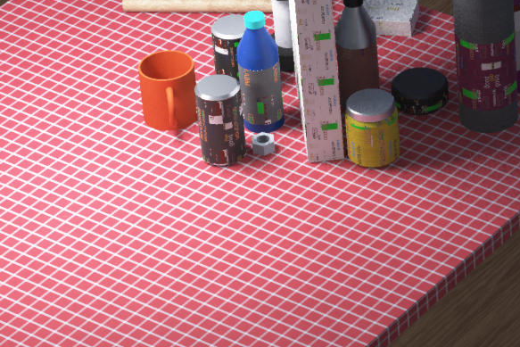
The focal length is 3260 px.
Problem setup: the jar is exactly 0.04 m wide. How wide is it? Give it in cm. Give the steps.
True size = 4.0 cm (given)
Answer: 4.0 cm
